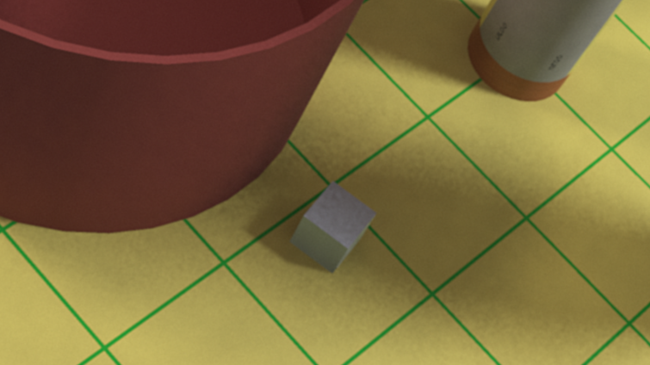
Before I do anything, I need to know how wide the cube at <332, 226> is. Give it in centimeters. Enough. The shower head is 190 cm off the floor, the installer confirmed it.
about 2.2 cm
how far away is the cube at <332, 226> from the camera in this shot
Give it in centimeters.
about 54.2 cm
